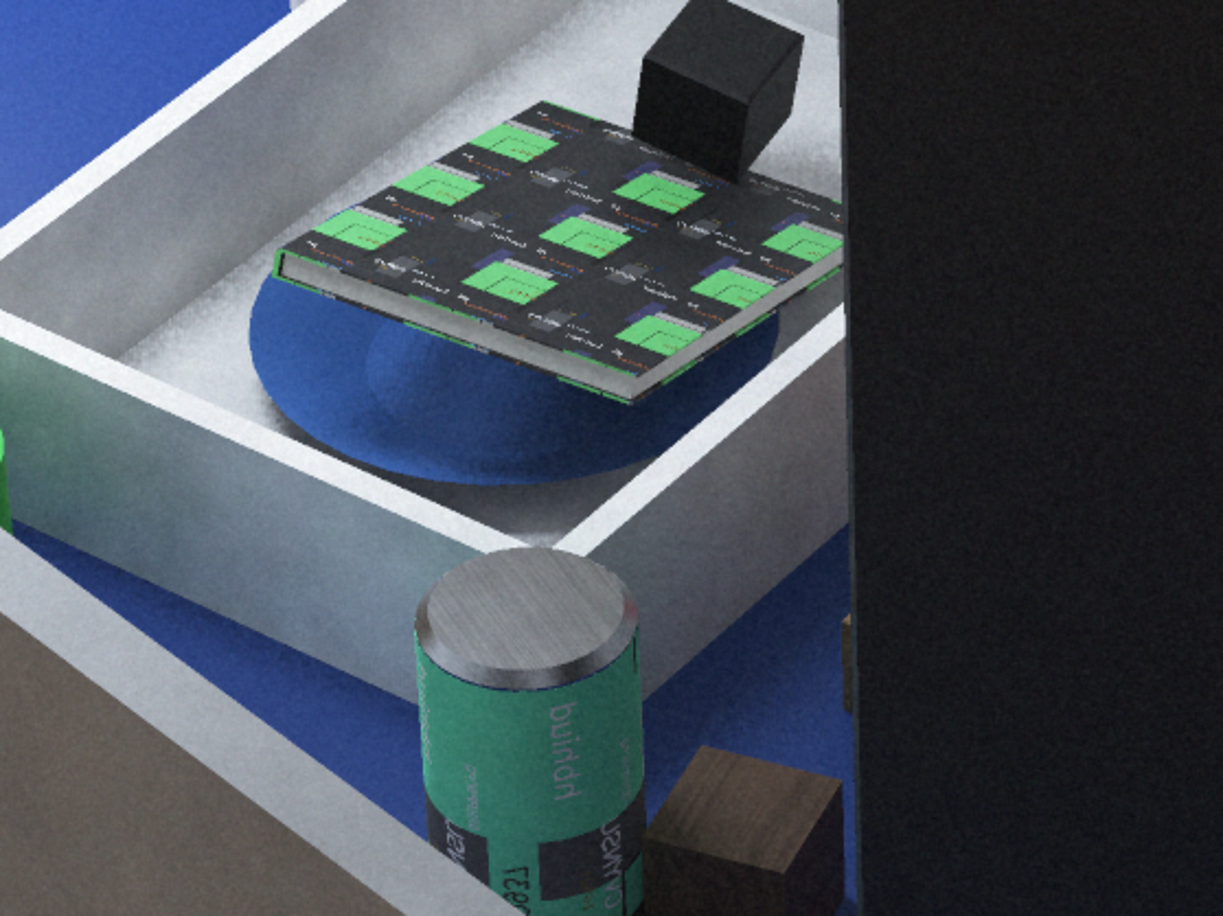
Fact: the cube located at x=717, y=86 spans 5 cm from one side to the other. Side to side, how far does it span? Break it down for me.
Physical span ≈ 5.0 cm (from the question)
There's nothing to calculate: the width is 5.0 cm.
